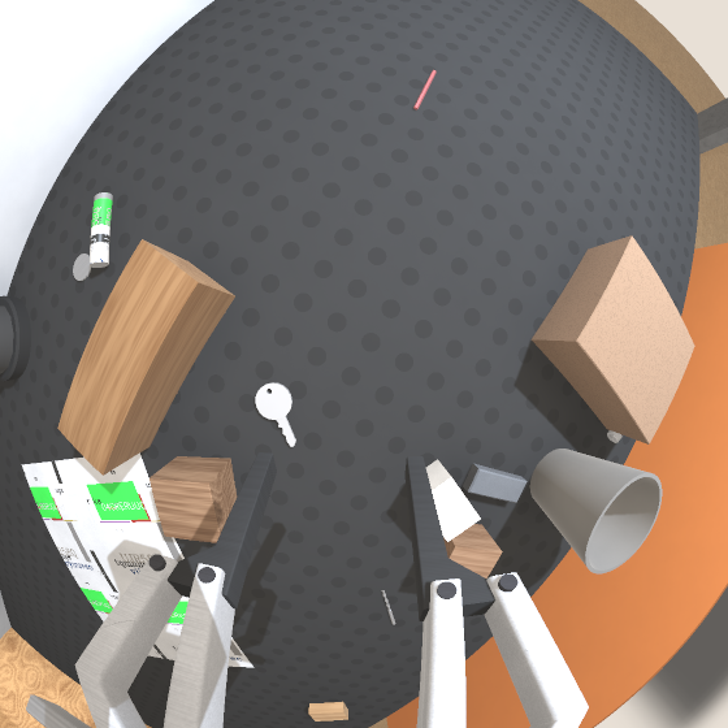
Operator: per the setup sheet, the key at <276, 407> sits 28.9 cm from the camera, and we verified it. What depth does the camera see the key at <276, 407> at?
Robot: 28.9 cm
